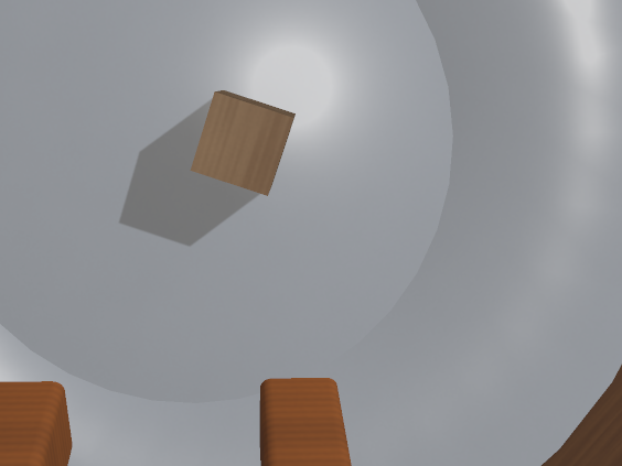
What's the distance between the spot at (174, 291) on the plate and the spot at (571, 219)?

Roughly 9.2 cm.

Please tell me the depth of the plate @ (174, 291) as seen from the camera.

Roughly 19.4 cm.

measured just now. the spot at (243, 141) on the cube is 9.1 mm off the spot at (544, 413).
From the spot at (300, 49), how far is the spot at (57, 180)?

Roughly 6.5 cm.

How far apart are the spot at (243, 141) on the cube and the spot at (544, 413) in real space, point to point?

9.1 mm can't be right. It looks like about 9.1 cm.

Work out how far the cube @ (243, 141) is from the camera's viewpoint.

Roughly 17 cm.

